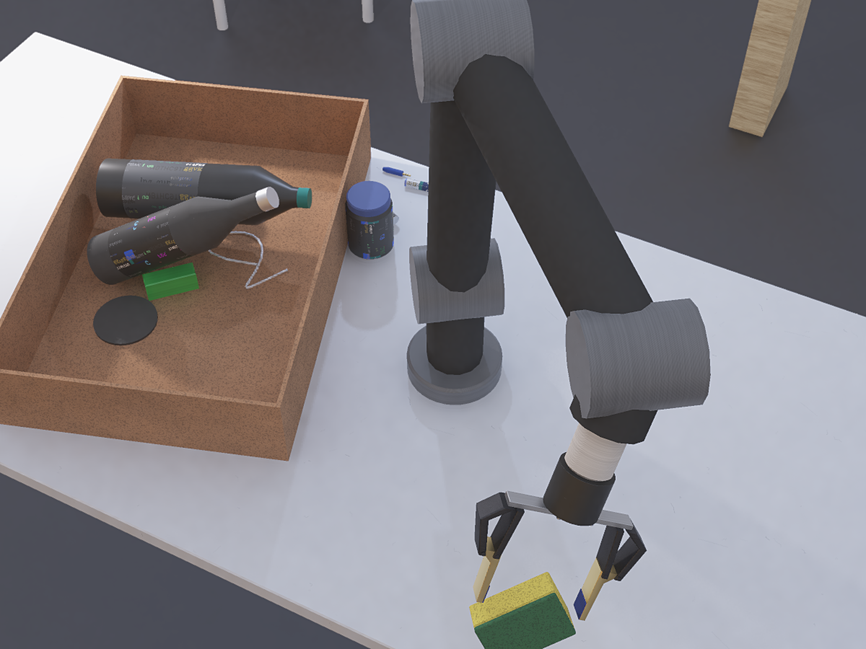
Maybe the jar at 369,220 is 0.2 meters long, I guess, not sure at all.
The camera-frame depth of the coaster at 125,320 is 1.8 meters.
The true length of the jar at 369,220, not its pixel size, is 0.1 meters.
